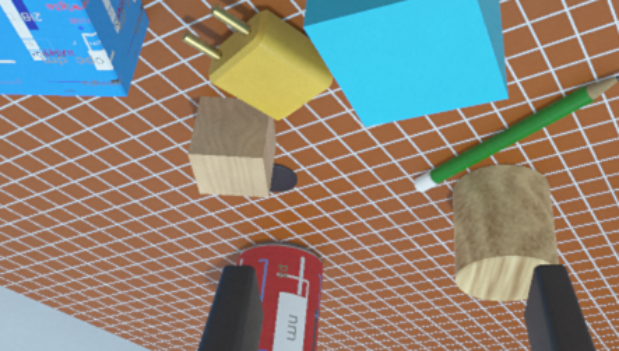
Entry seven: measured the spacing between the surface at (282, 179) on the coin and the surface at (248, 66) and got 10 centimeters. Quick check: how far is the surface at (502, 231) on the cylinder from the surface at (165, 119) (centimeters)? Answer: 15.7
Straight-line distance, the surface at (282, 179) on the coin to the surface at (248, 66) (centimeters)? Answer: 10
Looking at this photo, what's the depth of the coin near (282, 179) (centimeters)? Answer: 34.2
